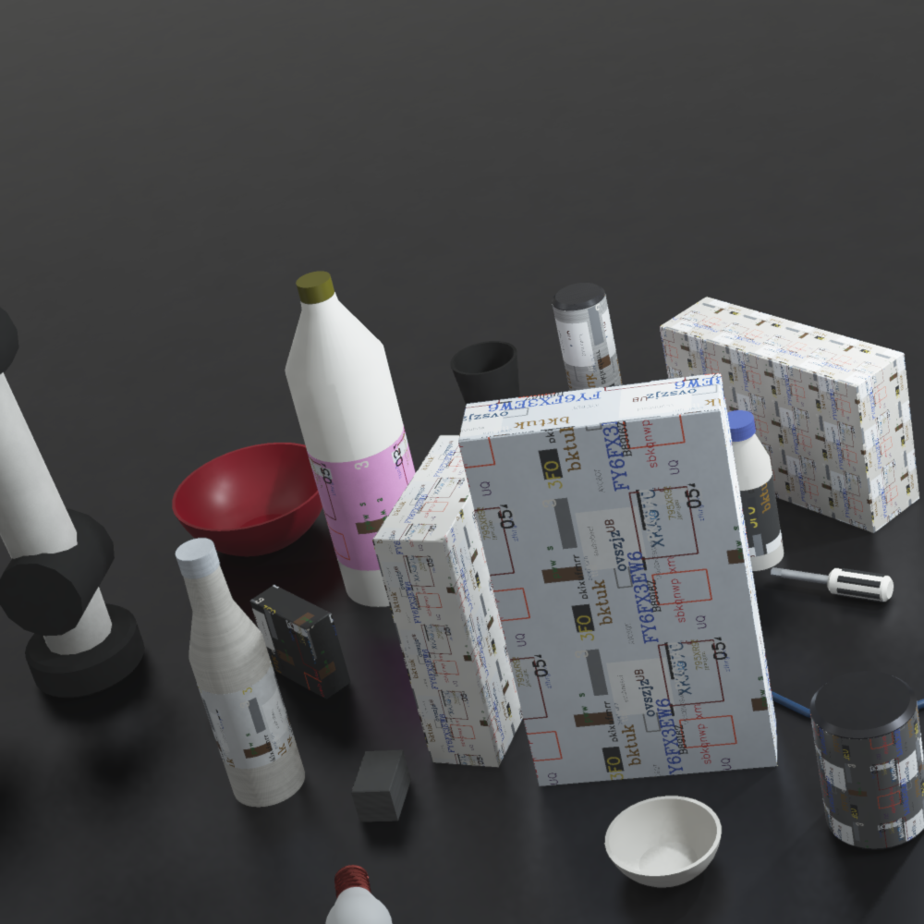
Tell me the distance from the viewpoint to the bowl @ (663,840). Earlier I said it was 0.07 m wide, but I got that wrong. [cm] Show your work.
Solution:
Physical size ≈ 8.2 cm
Edge pixels: (605, 841), (719, 841)
Size in pixels = 719 − 605 = 114 px
Focal length ≈ 2070 px
Depth = focal length × physical size / size in pixels = 2070 × 8.2 / 114 = 148.9 cm
